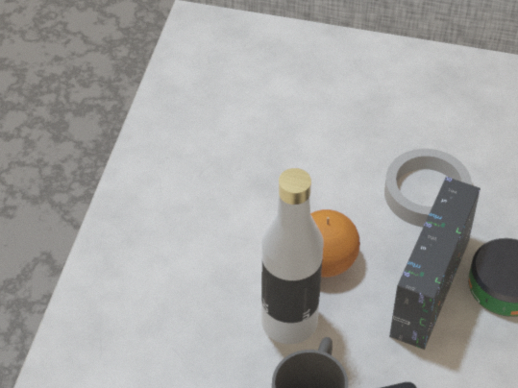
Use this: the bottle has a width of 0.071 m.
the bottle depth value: 1.384 m
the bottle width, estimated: 0.071 m
